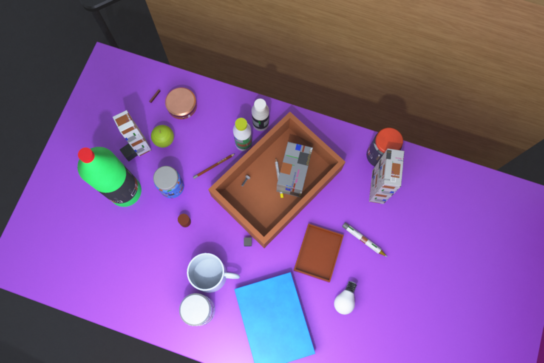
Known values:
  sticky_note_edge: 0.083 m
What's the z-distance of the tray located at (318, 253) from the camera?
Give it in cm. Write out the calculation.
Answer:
Real span ≈ 9.8 cm
Endpoints: (300, 247), (336, 258)
Span in the image = √((336 − 300)² + (258 − 247)²) = 38 px
Focal length ≈ 510 px
Distance = focal length × real span ÷ span in the image = 510 × 9.8 ÷ 38 = 131.5 cm
